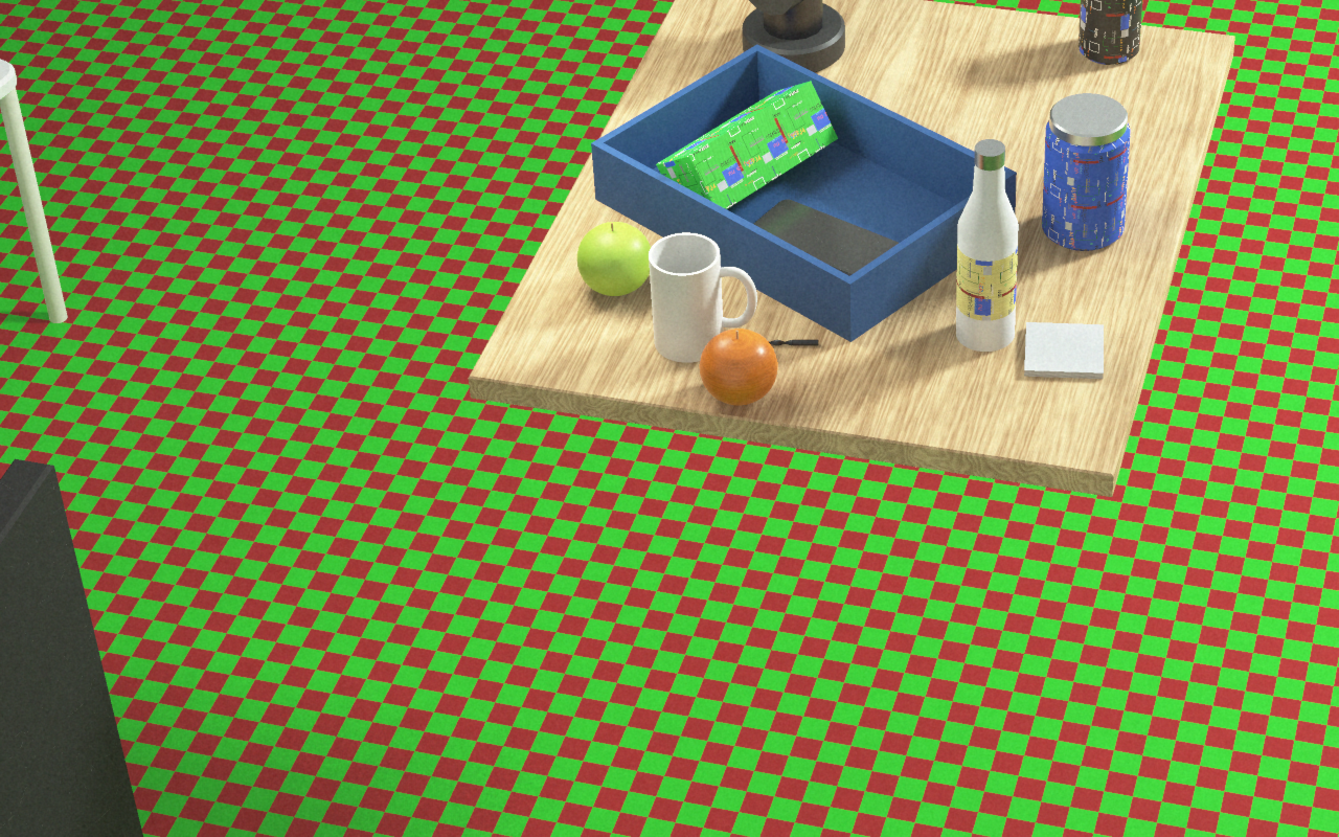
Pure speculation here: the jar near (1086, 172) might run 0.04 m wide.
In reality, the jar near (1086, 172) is 0.09 m wide.
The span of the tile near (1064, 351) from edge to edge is 0.08 m.
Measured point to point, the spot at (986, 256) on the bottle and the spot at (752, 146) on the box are 0.36 m apart.
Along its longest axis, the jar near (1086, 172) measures 0.17 m.
